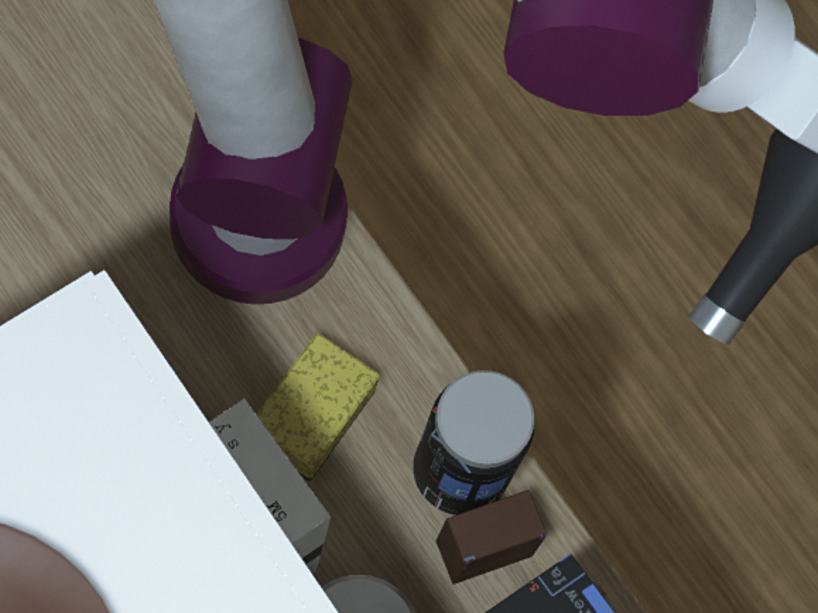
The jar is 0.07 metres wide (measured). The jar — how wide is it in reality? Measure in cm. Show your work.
Actual span: about 7.0 cm (from the question)
No estimate is needed, so the answer is 7.0 cm.
